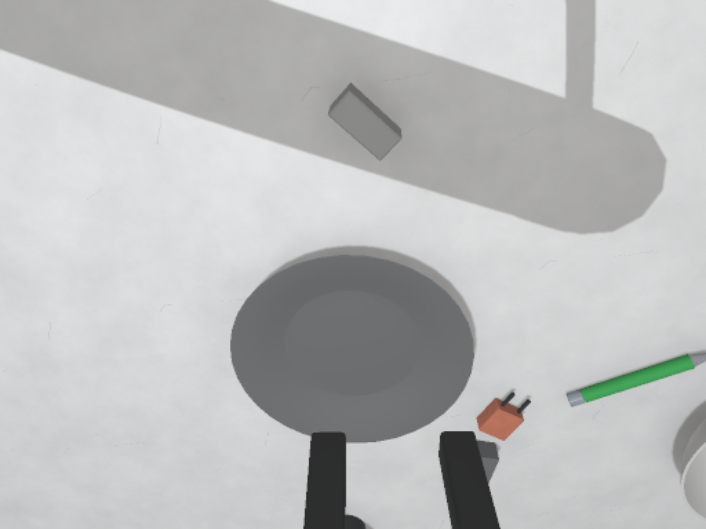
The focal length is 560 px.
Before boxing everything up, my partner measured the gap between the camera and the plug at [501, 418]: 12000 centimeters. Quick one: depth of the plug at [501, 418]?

That 12000 centimeters doesn't fit this picture. I'd estimate 55.3 centimeters.

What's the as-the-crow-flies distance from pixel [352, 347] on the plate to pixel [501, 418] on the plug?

Around 16.5 centimeters.

